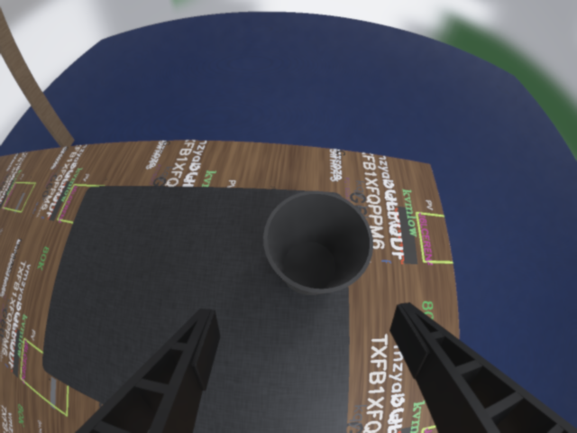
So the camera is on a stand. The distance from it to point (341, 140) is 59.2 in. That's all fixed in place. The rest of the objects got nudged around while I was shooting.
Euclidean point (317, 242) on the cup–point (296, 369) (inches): 4.9
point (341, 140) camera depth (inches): 59.2
